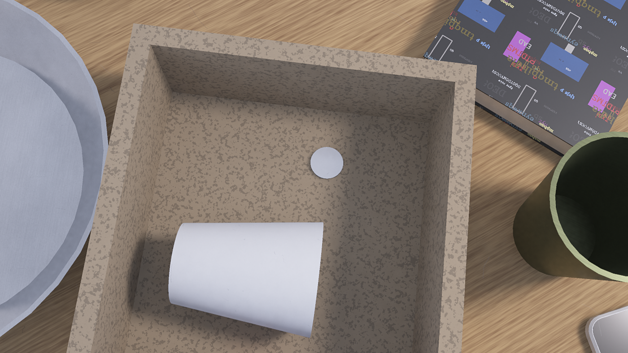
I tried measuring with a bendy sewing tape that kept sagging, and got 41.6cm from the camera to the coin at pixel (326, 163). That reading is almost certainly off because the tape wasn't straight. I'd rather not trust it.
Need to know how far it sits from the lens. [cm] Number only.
42.8
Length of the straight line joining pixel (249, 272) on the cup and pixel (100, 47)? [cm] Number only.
20.6
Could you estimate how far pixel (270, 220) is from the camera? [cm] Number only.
41.9
